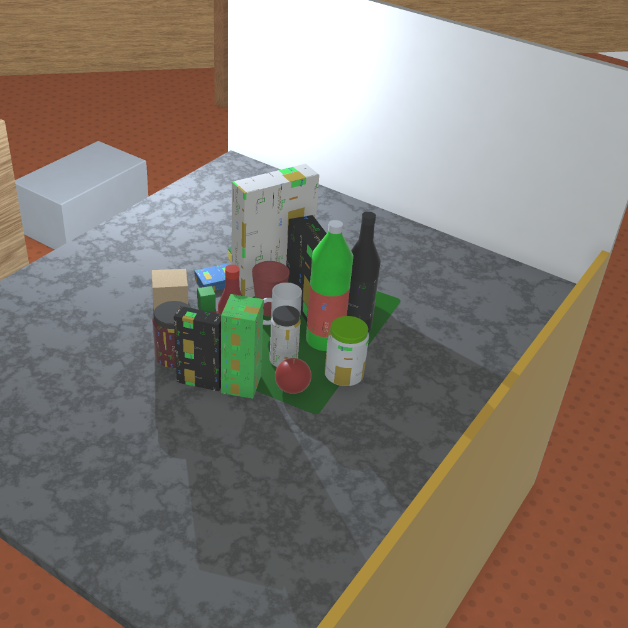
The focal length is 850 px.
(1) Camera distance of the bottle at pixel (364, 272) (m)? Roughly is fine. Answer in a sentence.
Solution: It's roughly 1.9 m from the lens.
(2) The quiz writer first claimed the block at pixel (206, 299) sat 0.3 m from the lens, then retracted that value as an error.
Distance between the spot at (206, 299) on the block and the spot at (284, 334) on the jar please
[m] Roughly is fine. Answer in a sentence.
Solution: That's roughly 0.3 m.
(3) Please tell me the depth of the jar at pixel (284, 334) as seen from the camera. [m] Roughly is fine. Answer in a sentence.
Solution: The depth is 1.8 m.
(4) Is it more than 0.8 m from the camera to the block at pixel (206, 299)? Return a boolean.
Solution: true
